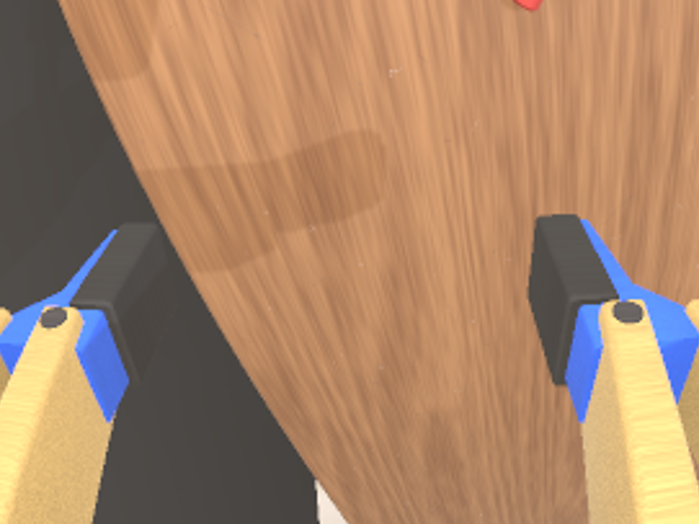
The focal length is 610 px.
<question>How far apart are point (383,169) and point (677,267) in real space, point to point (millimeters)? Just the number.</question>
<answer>143</answer>
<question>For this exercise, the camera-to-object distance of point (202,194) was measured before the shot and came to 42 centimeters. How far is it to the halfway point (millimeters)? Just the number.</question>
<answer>210</answer>
